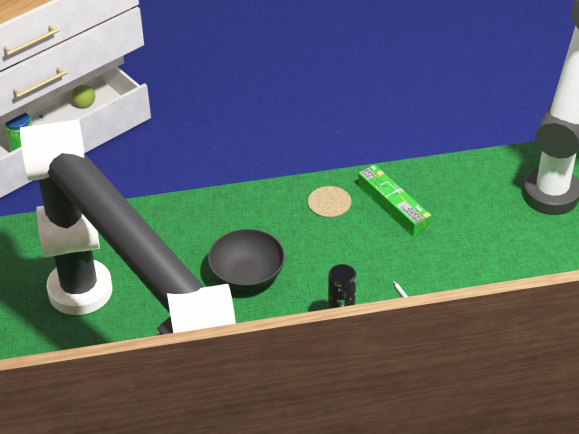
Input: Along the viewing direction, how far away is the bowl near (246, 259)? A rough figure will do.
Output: 2.7m
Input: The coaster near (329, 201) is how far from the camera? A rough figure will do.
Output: 2.8m
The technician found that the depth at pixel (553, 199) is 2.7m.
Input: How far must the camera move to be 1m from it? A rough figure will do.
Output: 1.7m
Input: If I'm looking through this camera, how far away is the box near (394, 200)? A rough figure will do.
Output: 2.7m
